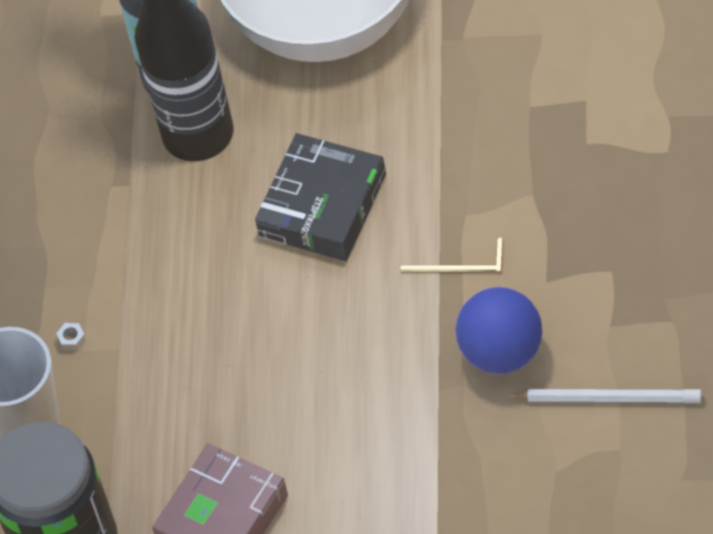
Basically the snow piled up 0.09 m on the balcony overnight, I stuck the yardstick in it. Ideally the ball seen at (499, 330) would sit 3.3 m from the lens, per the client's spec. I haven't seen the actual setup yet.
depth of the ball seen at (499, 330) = 2.7 m
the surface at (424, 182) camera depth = 2.85 m
